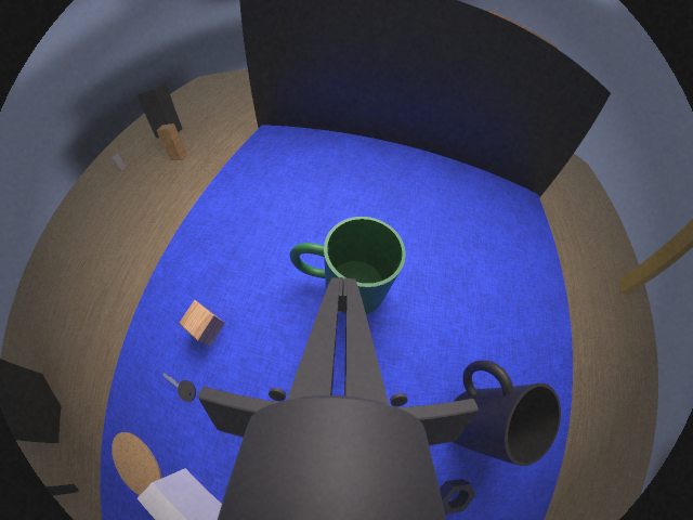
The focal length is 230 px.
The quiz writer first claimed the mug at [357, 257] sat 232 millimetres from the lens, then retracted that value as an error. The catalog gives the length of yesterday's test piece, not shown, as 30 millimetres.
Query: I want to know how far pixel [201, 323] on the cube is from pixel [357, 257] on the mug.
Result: About 191 millimetres.
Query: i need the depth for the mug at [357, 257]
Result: About 276 millimetres.
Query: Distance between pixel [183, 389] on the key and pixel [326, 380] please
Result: About 234 millimetres.
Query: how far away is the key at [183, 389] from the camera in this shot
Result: About 191 millimetres.
